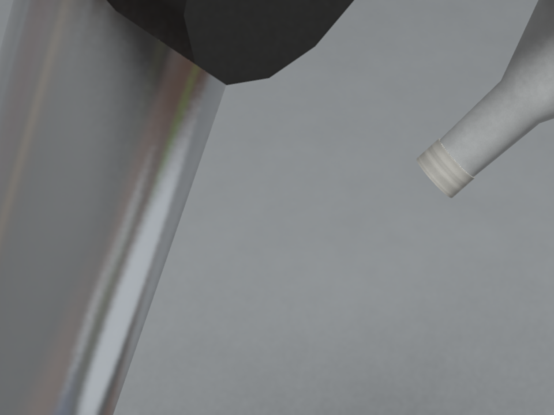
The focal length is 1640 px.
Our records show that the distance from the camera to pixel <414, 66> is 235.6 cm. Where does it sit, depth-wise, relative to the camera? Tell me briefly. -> That's 235.6 cm.
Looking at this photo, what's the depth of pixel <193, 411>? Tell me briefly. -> The camera is 191 cm from pixel <193, 411>.
